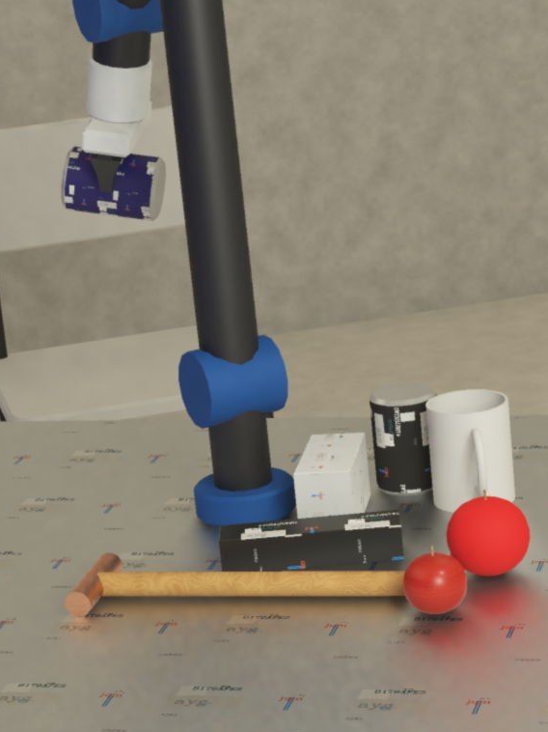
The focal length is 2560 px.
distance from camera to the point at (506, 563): 8 ft.
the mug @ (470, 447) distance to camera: 9 ft.
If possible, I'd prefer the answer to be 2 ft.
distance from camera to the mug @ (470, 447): 9 ft.
